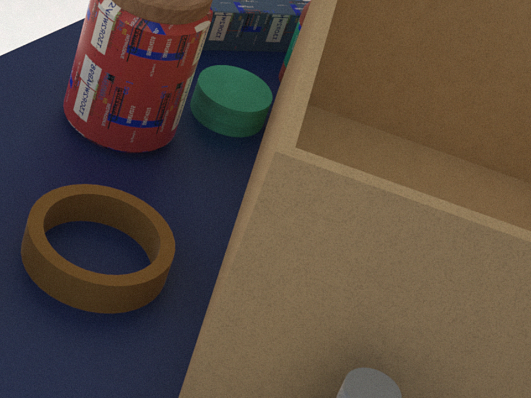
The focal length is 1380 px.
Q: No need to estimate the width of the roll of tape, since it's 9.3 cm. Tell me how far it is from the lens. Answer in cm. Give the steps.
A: Real size = 9.3 cm, as given
Endpoints: (25, 227), (168, 269)
Apparent size = √((168 − 25)² + (269 − 227)²) = 149 px
Depth = focal length × real size / apparent size = 1380 × 9.3 / 149 = 86.1 cm
